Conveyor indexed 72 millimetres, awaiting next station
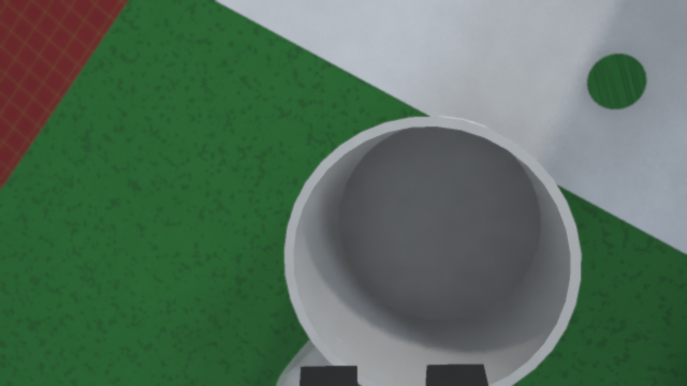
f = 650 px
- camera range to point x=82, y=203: 308 millimetres
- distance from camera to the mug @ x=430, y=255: 276 millimetres
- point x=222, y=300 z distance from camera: 301 millimetres
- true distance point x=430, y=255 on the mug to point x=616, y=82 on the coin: 102 millimetres
